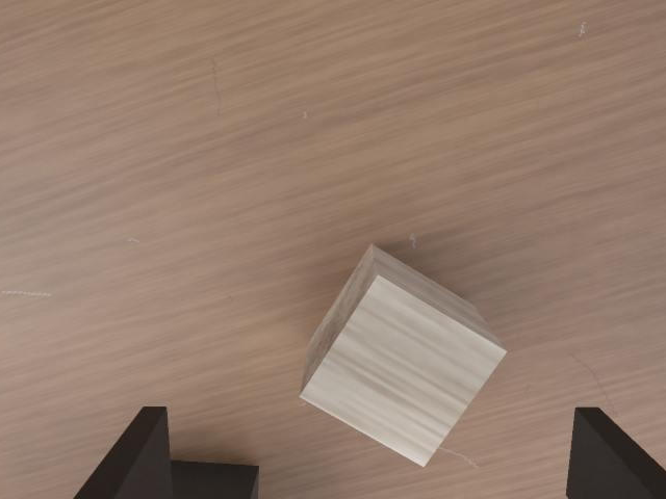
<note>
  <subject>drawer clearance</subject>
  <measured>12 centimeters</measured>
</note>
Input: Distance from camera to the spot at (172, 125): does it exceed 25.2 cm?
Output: Nope
